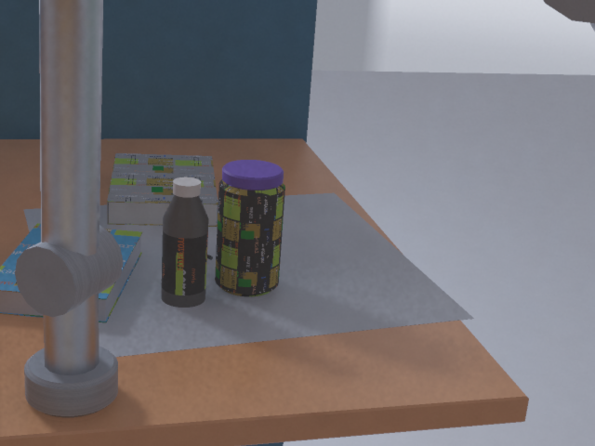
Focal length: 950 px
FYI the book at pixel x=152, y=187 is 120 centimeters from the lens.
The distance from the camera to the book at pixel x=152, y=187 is 120 centimeters.
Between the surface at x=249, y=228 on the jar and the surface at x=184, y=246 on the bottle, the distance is 7 centimeters.
